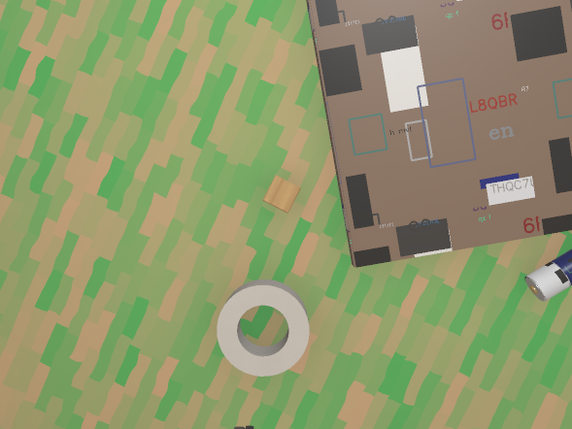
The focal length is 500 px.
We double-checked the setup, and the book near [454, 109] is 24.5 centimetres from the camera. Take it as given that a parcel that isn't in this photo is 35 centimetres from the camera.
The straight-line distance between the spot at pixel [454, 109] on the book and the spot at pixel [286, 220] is 10.1 centimetres.
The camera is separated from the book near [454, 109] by 24.5 centimetres.
